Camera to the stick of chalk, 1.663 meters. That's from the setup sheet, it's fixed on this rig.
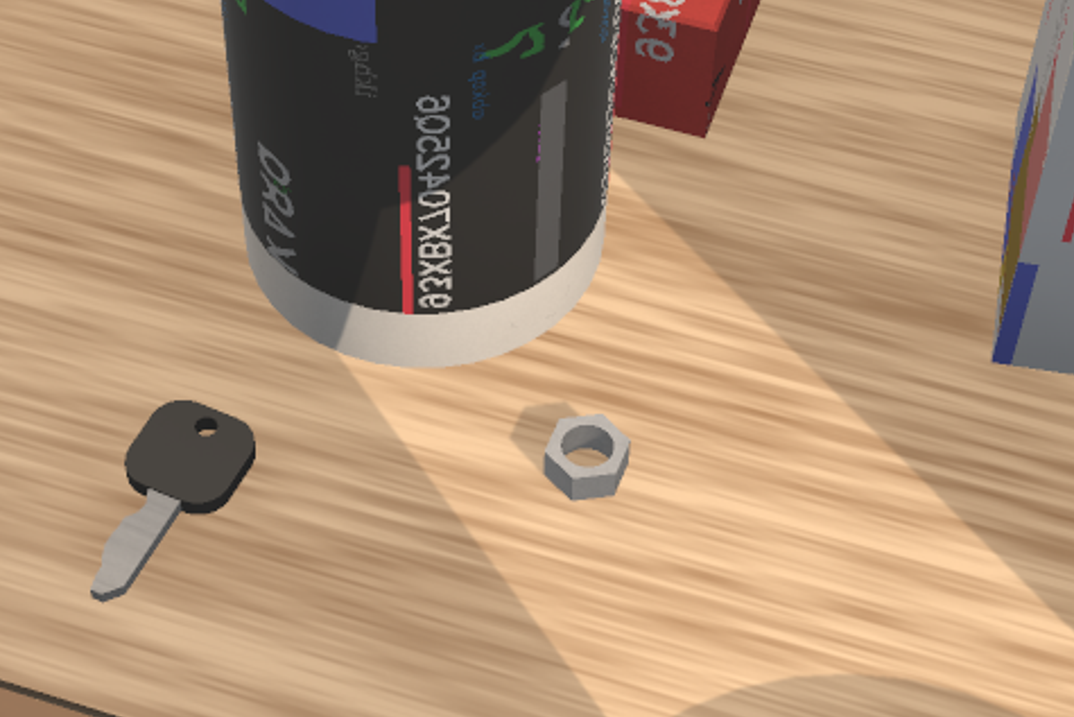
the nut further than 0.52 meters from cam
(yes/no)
no
